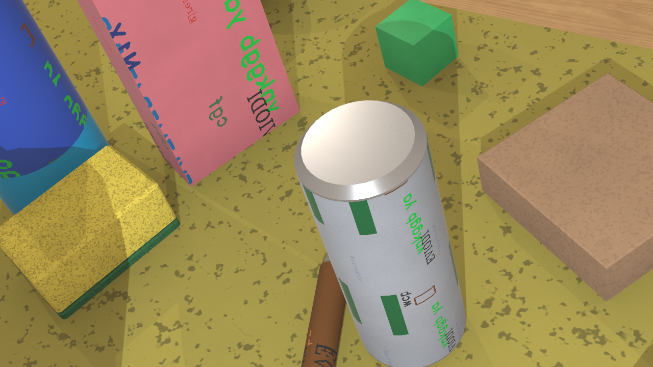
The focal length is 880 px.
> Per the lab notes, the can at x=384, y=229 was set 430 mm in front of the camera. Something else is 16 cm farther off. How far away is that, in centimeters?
59 cm
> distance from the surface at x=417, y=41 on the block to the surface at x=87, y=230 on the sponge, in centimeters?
27.9 cm
